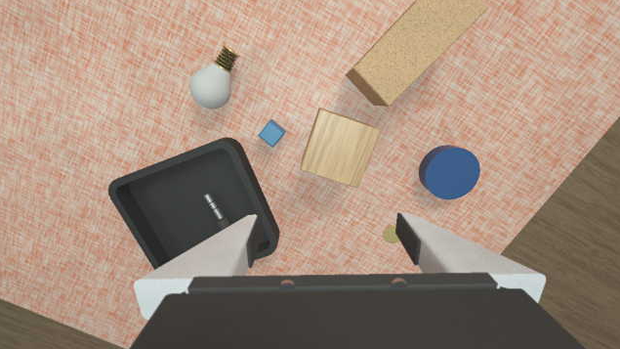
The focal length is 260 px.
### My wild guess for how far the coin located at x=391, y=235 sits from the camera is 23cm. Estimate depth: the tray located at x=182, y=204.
Close to 27.3cm.

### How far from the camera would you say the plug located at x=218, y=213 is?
I'd estimate 26.5cm.

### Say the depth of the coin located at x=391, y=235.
It's 28cm away.

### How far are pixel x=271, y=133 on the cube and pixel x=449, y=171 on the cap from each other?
I'd say 17.1cm.

